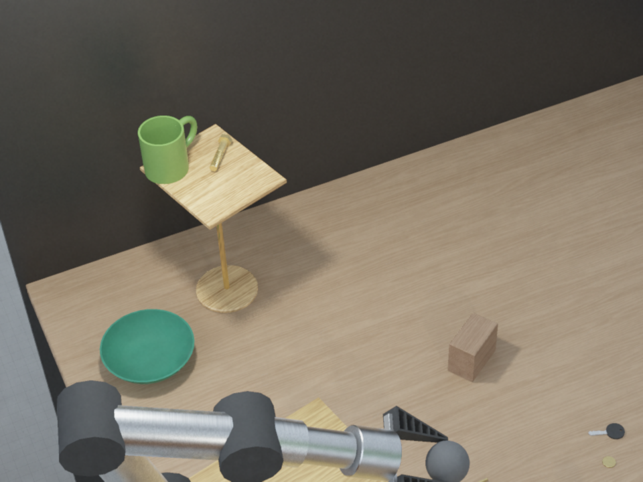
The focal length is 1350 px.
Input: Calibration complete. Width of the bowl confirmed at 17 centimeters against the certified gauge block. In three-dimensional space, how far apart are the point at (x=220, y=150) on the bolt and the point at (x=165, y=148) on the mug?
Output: 12 centimeters
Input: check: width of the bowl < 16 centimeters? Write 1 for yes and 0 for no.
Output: 0
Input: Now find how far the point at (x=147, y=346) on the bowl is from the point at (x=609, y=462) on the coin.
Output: 85 centimeters
